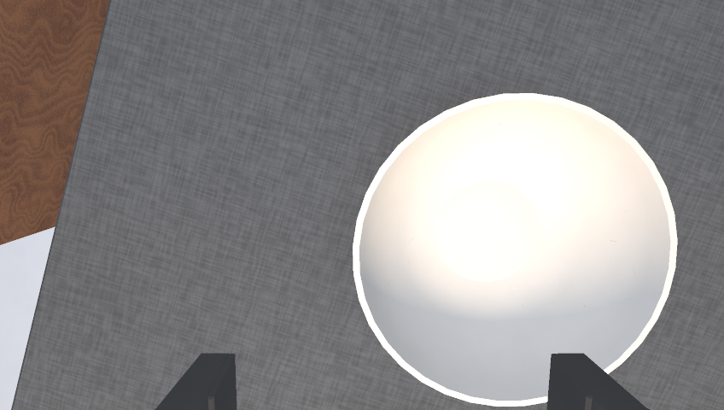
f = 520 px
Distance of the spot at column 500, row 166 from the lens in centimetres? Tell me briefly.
27.7 cm, roughly.

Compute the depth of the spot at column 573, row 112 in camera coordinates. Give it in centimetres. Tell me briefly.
22.4 cm, roughly.

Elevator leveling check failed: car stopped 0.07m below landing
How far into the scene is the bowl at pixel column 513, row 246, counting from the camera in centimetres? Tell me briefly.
Somewhere near 28.5 cm.

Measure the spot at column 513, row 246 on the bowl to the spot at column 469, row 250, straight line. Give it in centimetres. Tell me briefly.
Close to 2.4 cm.

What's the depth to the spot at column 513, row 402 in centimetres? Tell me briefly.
Depth: 24.2 cm.

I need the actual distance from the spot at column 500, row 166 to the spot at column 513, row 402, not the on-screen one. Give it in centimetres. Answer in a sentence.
I get 11.8 cm.

